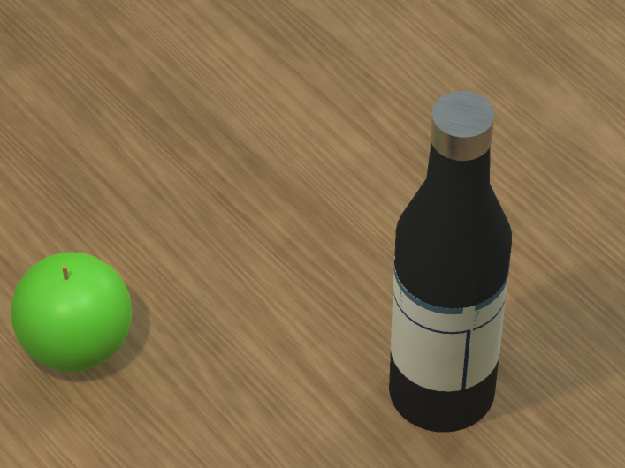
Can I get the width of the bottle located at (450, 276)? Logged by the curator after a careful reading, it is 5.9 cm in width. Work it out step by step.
Physical size = 5.9 cm (your figure)
No estimate is needed, so the answer is 5.9 cm.
